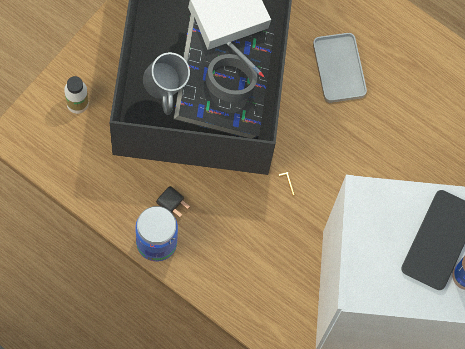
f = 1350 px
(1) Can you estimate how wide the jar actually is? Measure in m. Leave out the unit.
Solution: 0.07
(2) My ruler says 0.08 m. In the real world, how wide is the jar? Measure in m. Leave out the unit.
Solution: 0.08
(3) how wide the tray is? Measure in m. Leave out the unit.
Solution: 0.09
